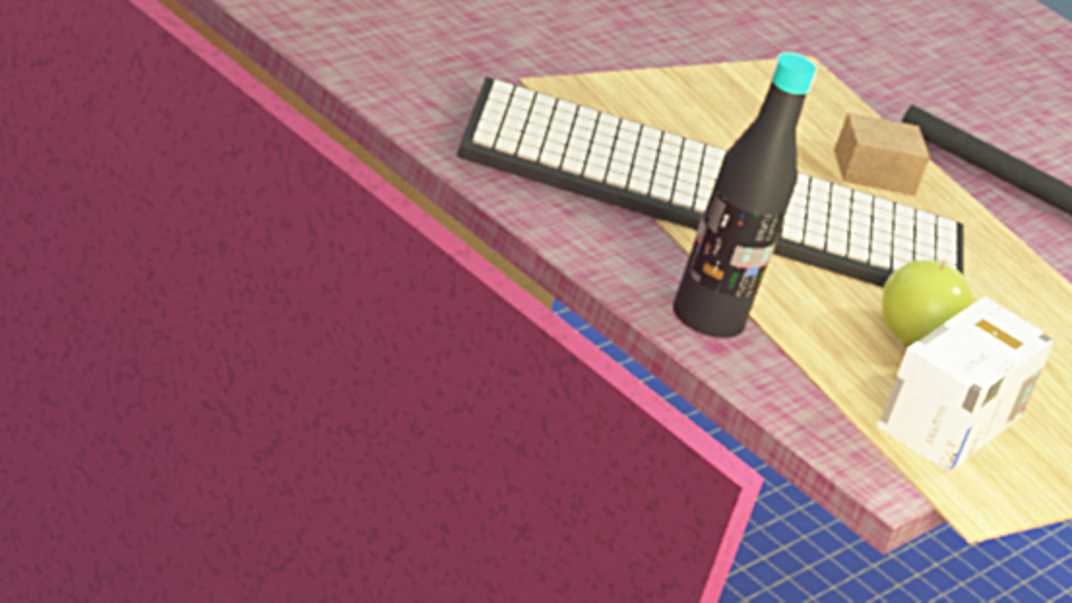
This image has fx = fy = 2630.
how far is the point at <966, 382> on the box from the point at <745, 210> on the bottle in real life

21 centimeters.

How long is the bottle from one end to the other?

24 centimeters.

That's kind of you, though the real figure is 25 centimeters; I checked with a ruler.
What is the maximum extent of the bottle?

25 centimeters.

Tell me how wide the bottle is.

6 centimeters.

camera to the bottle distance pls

208 centimeters.

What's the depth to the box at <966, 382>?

202 centimeters.

